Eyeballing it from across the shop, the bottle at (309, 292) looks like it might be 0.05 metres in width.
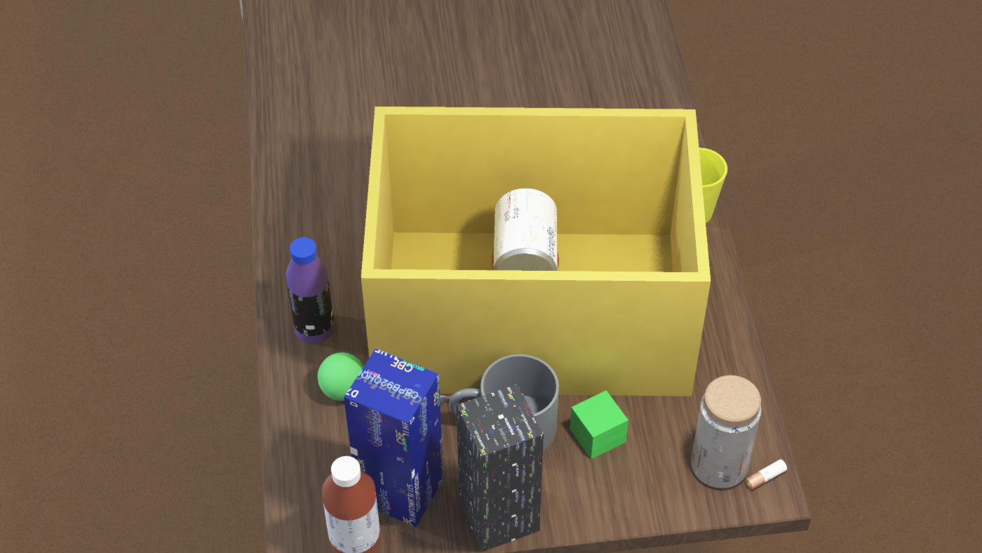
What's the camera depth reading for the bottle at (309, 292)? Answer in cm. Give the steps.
Physical size ≈ 4.8 cm
Opposite edges: (289, 293), (329, 287)
Apparent size = √((329 − 289)² + (293 − 287)²) = 40 px
Focal length ≈ 1640 px
Depth = focal length × physical size / apparent size = 1640 × 4.8 / 40 = 196.8 cm
